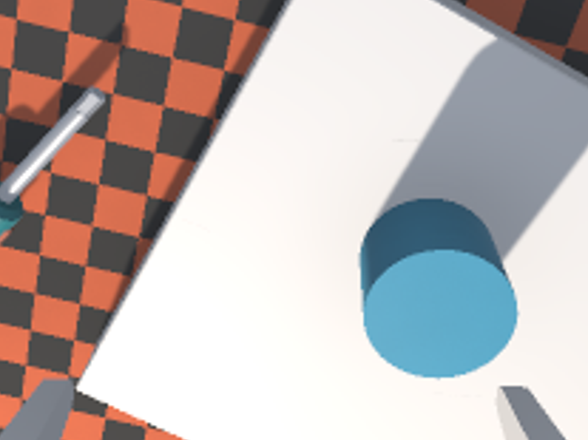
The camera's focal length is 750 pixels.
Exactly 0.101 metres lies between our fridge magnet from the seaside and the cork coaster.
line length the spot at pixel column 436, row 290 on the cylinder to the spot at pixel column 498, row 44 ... 0.084 metres
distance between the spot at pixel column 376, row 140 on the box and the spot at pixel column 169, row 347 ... 0.122 metres
